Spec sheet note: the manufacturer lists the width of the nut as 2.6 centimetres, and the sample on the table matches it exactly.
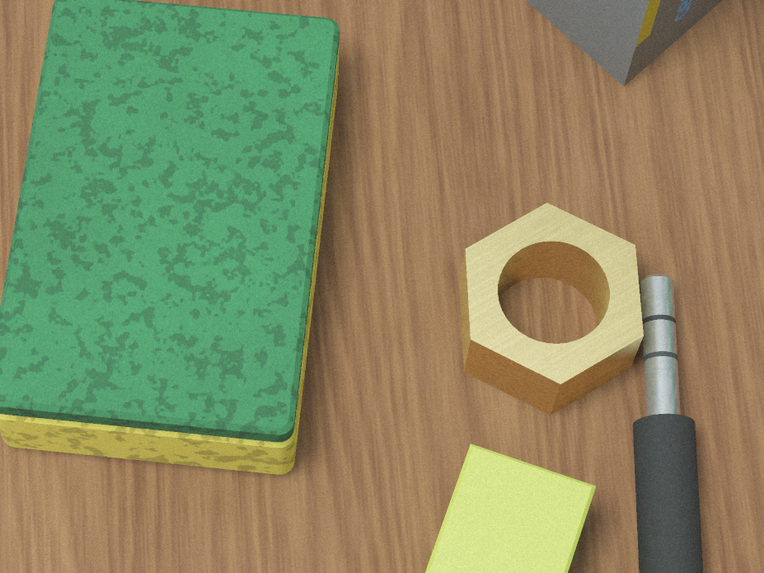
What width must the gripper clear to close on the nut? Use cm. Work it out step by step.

Physical span ~ 2.6 cm (as stated)
No estimate is needed, so the answer is 2.6 cm.
